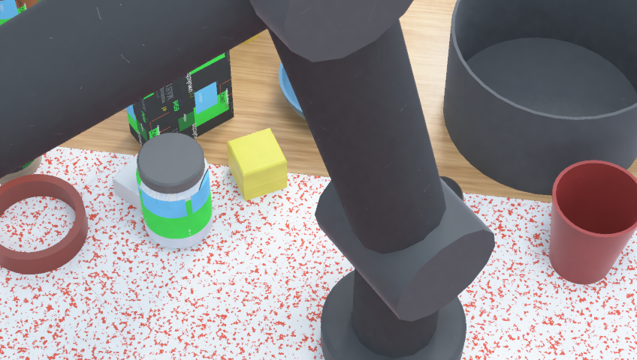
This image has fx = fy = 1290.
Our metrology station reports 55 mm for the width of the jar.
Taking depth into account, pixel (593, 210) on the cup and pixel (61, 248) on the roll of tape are 430 mm apart.
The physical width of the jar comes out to 55 mm.
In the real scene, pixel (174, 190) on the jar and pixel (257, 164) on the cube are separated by 95 mm, point to point.
